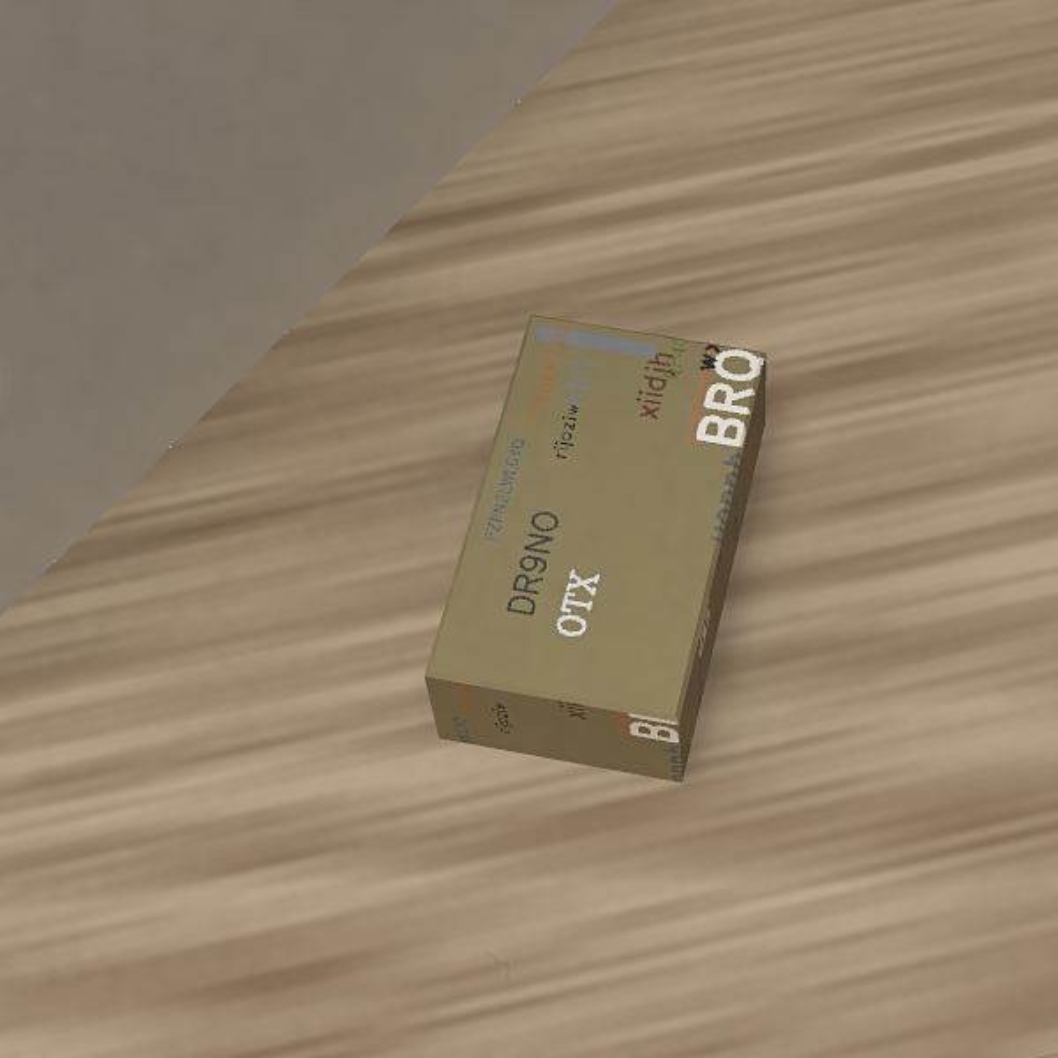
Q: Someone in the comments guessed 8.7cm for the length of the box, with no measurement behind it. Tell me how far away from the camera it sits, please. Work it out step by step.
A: True size: about 7.5 cm
Endpoints: (547, 757), (644, 334)
Apparent size = sqrt((644 - 547)^2 + (757 - 334)^2) = 434 px
Focal length: about 2560 px
Distance = focal length * true size / apparent size = 2560 * 7.5 / 434 = 44.2 cm
